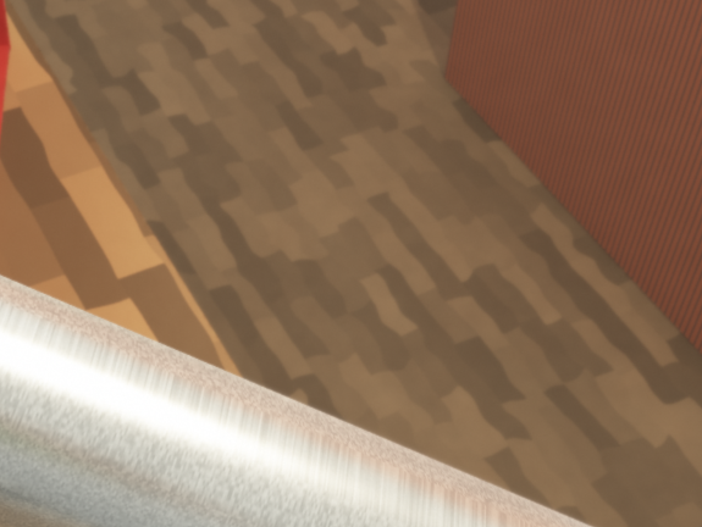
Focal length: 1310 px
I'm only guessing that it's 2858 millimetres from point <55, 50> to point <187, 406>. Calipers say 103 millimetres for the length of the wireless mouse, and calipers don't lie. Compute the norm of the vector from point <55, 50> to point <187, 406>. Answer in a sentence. The Euclidean distance from point <55, 50> to point <187, 406> measures 2168 millimetres.
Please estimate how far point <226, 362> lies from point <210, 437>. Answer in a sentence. The vector from point <226, 362> to point <210, 437> has a length of 514 millimetres.
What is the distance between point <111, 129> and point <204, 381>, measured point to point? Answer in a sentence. As the crow flies, point <111, 129> to point <204, 381> is 1976 millimetres.
